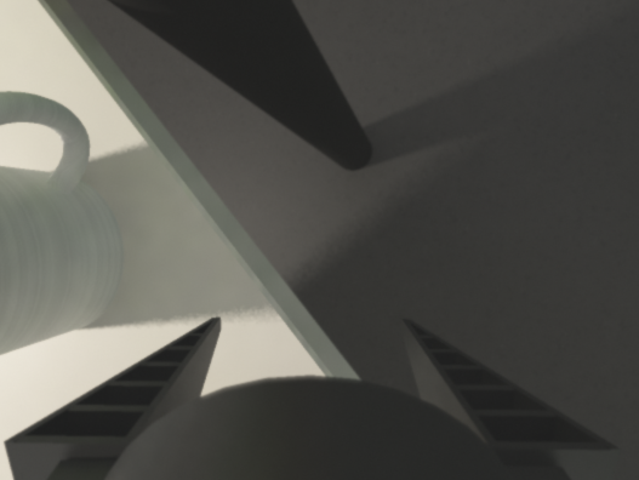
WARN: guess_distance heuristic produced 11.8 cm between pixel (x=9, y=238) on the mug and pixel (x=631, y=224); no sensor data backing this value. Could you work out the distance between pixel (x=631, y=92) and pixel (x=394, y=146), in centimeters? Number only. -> 48
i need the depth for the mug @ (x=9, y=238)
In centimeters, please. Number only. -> 14.2
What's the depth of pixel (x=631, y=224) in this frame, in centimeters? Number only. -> 88.8
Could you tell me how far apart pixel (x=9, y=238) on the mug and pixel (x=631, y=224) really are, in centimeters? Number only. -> 106.1
